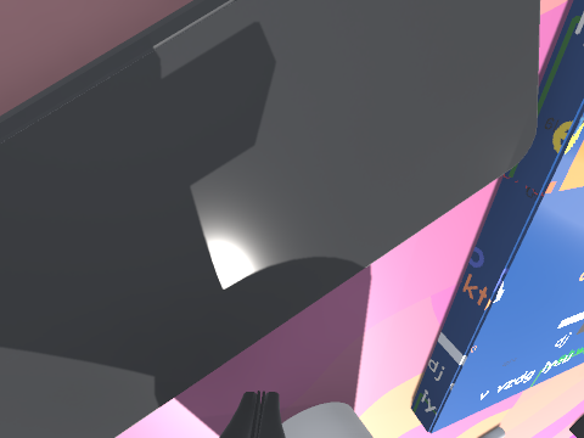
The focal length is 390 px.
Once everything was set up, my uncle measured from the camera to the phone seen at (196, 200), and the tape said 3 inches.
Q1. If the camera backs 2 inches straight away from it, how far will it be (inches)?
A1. 5

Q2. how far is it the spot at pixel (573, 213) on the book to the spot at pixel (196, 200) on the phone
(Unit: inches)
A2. 4.8

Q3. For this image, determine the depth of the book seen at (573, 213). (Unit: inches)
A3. 5

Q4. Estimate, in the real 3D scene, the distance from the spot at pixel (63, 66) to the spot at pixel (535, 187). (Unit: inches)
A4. 4.8

